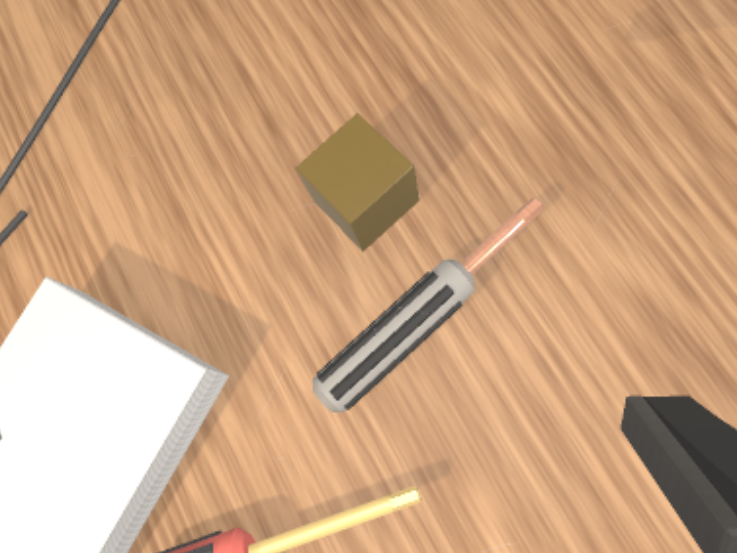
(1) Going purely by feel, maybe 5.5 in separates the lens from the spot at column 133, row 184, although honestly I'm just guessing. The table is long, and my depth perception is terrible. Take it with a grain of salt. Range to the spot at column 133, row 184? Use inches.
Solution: Seen from the camera, the spot at column 133, row 184 lies at a depth of 10.5 in.
